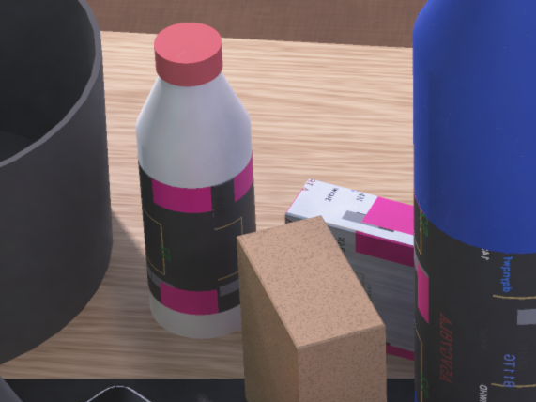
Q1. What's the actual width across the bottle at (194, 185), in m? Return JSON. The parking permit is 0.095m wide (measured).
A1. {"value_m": 0.05}

